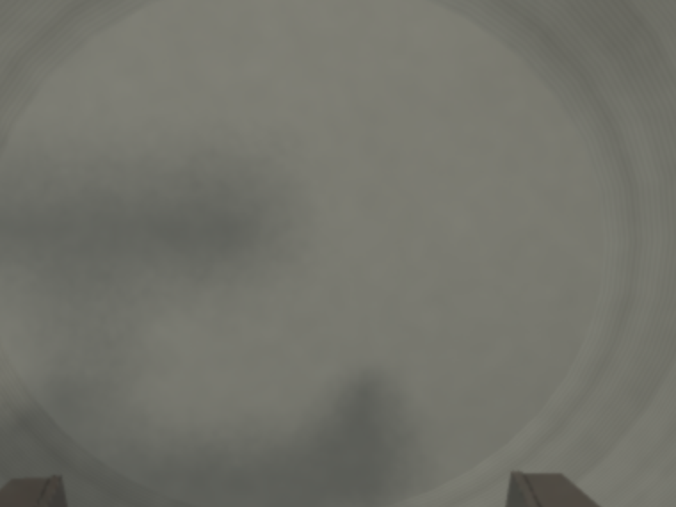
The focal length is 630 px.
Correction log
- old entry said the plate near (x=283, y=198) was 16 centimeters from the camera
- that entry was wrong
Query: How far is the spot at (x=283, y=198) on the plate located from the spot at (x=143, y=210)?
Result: Approx. 3.3 centimeters.
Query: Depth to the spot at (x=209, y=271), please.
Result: Approx. 15.2 centimeters.
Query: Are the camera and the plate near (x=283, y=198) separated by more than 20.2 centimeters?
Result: No.
